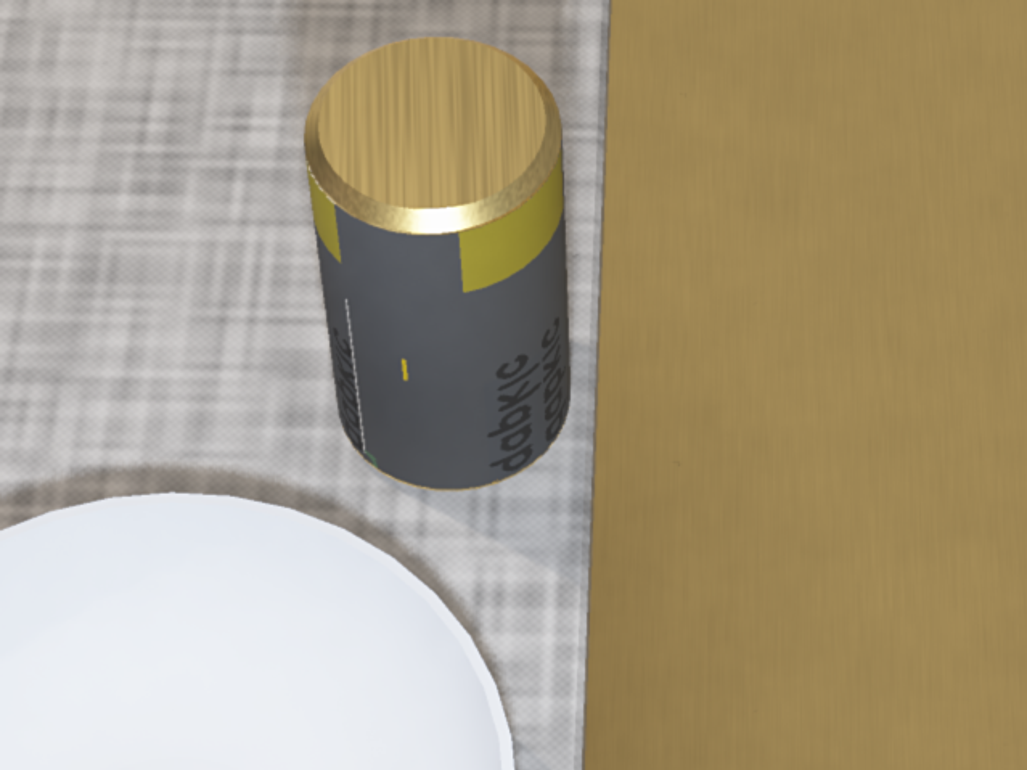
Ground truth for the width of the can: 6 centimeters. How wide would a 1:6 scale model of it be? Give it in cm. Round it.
That would be 1 centimeter.

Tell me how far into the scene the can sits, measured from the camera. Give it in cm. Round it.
That's 78 centimeters.

